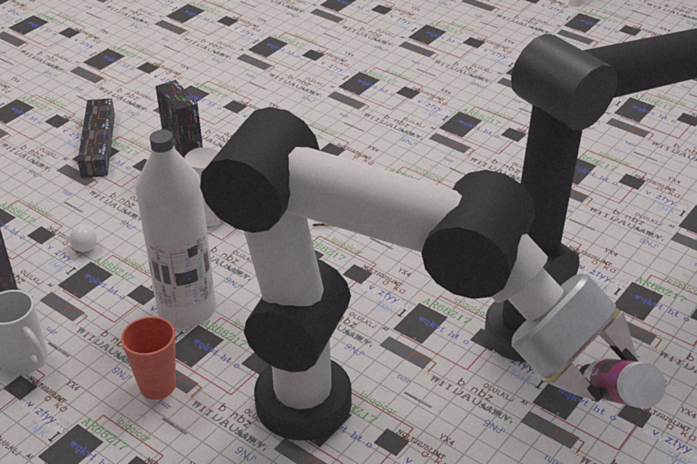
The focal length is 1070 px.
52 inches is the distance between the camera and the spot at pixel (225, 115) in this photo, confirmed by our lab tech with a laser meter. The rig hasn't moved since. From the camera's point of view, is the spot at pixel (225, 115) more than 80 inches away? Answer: no
